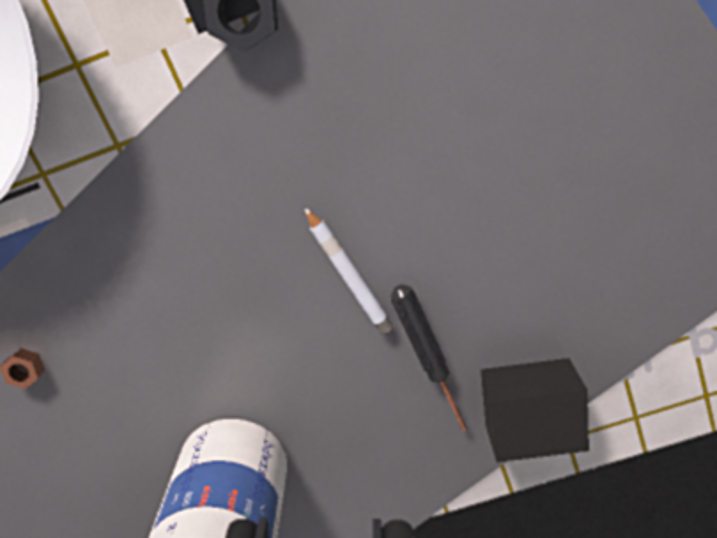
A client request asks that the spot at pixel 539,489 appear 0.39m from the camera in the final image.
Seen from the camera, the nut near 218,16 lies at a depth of 0.32m.
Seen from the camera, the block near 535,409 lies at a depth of 0.38m.
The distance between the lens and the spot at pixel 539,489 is 1.56m.
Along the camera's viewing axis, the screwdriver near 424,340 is 0.39m out.
